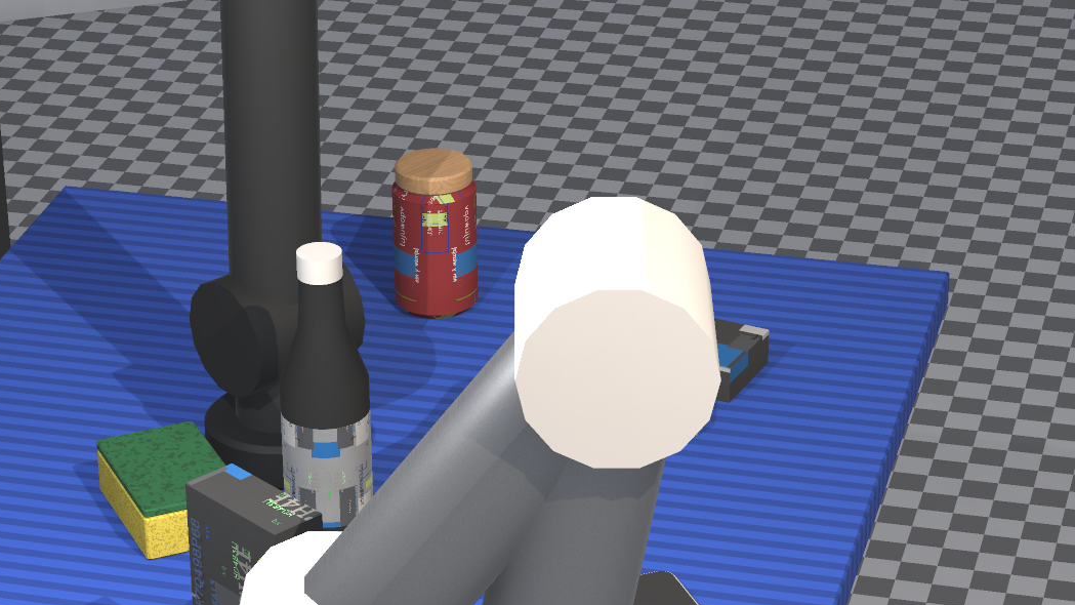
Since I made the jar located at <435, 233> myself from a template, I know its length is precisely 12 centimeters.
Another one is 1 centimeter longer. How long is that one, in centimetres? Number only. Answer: 13
